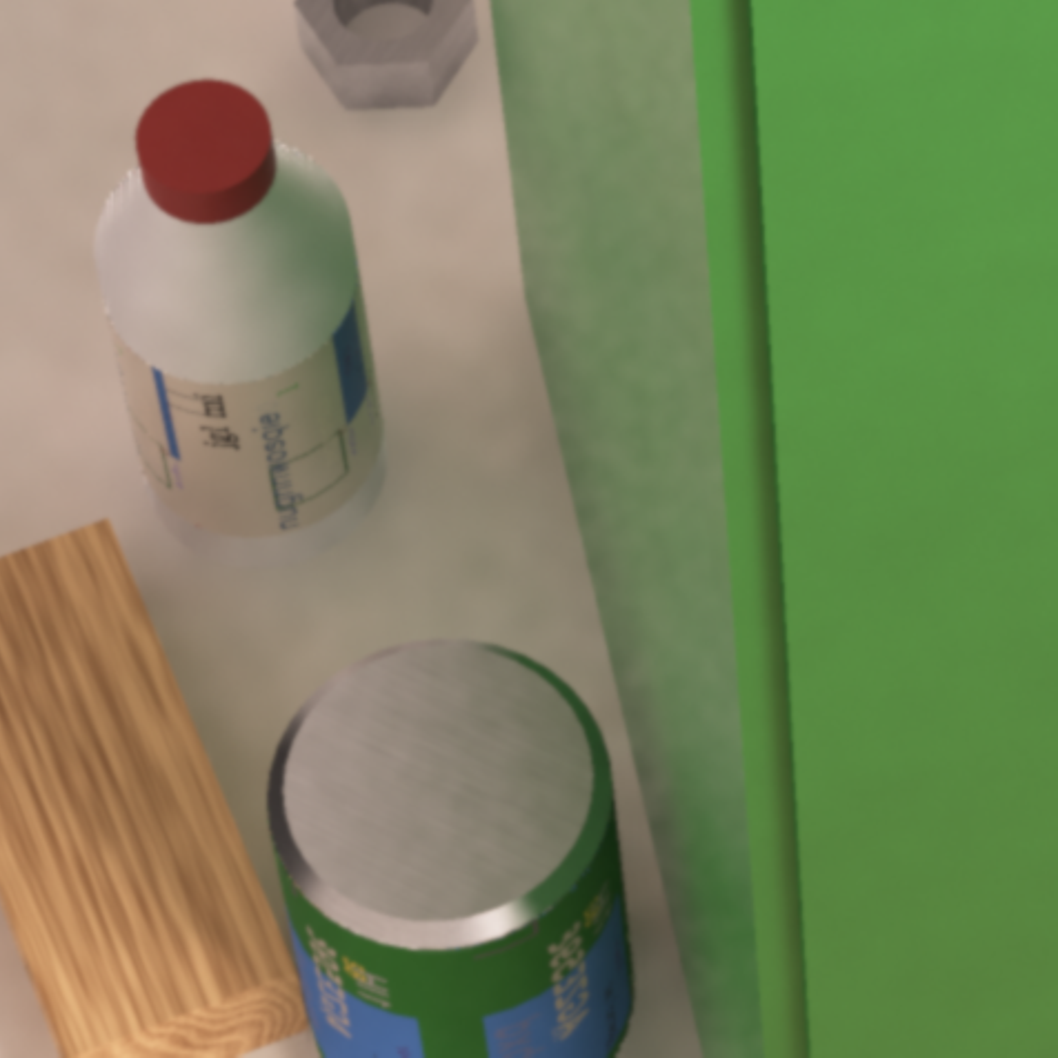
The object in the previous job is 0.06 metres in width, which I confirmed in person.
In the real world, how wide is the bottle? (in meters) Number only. 0.06
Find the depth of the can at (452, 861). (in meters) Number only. 1.36
